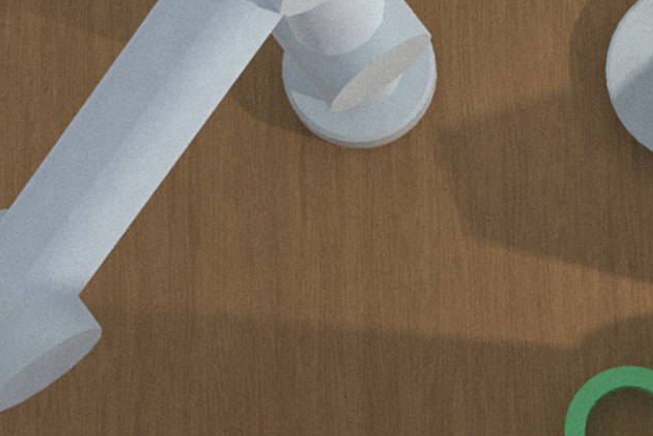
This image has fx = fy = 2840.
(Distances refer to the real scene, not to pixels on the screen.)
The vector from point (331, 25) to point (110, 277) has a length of 0.43 meters.
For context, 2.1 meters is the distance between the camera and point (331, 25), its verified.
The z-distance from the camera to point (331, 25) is 2.1 meters.
